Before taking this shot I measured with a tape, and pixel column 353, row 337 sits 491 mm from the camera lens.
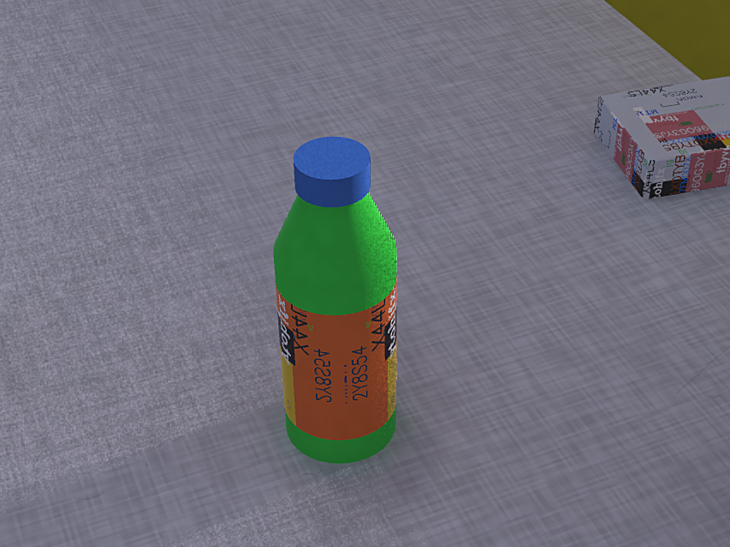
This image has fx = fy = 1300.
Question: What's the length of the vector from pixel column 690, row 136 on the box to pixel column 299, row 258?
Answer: It comes to 287 mm.

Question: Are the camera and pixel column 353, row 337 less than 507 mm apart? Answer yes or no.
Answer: Yes

